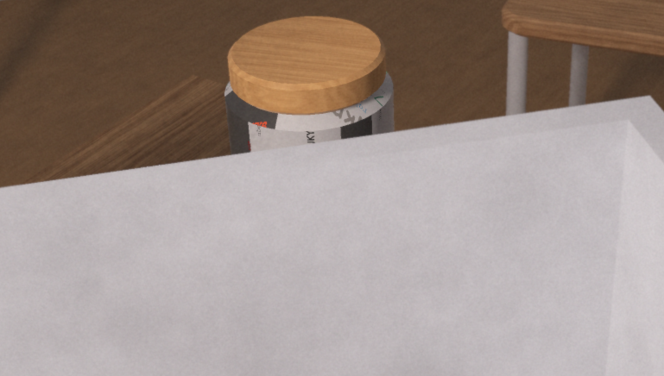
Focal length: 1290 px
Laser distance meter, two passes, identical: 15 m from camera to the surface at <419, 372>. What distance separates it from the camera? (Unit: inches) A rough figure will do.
It looks closer to 15 inches, so I'd double-check that 15 m.

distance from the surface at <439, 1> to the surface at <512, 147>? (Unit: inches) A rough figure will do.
Straight line: 102 inches.

